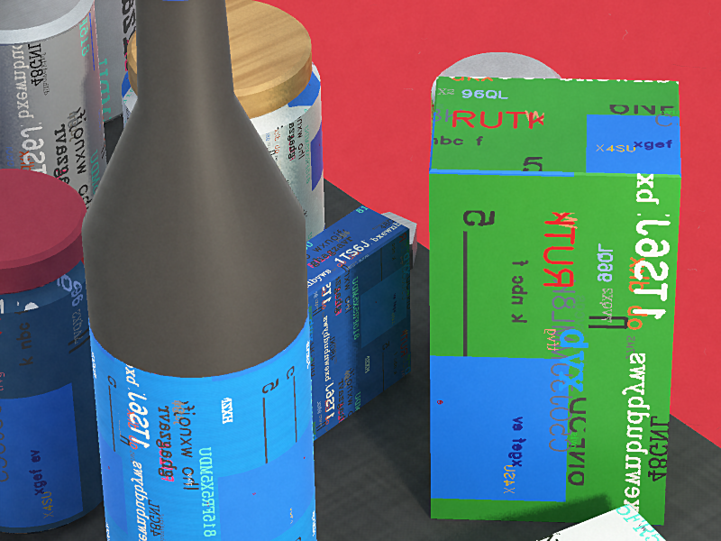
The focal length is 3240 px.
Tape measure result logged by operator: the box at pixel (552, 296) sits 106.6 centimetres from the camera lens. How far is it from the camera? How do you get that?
Depth = 106.6 cm (given)
No estimate is needed, so the answer is 106.6 cm.
